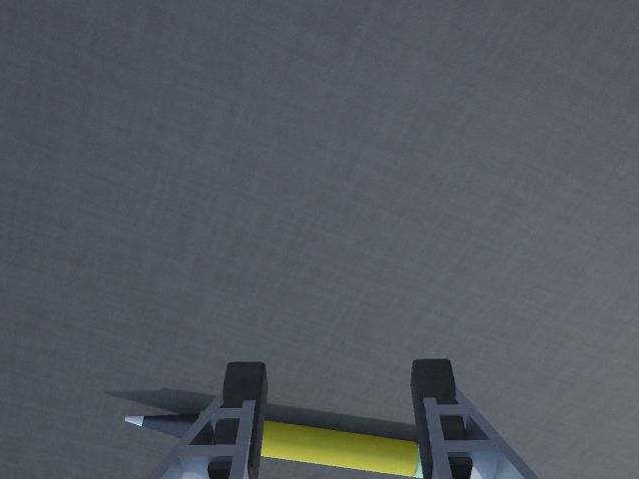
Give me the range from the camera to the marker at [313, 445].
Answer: 0.258 metres
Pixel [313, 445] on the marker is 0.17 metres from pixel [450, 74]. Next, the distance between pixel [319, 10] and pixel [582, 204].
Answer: 0.106 metres
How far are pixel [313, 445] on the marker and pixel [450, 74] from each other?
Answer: 0.17 metres
